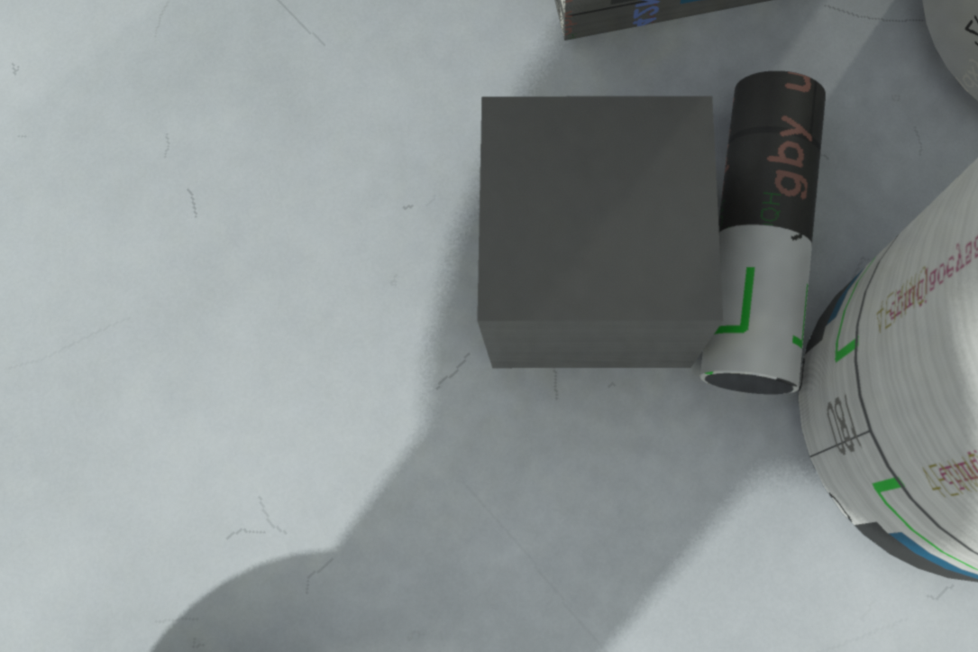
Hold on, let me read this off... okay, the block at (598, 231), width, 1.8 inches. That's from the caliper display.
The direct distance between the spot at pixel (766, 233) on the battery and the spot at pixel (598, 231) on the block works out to 1.8 inches.
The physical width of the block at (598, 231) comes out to 1.8 inches.
